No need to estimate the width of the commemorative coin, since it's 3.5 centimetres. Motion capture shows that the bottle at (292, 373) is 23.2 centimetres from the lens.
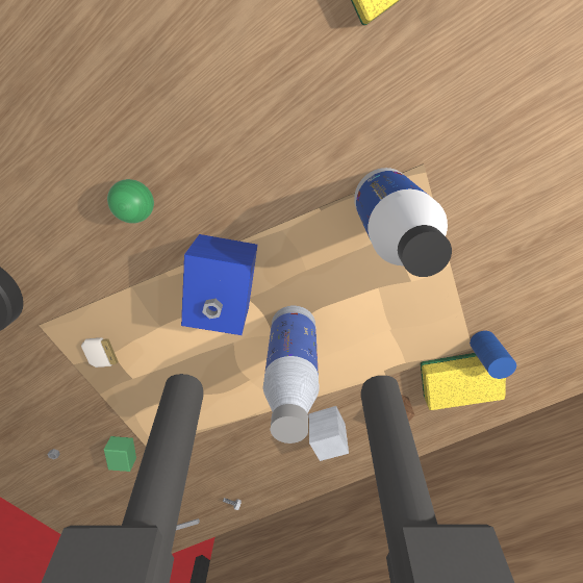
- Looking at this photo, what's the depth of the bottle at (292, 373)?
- 23.2 centimetres.
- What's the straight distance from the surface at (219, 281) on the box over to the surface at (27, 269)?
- 16.8 centimetres.
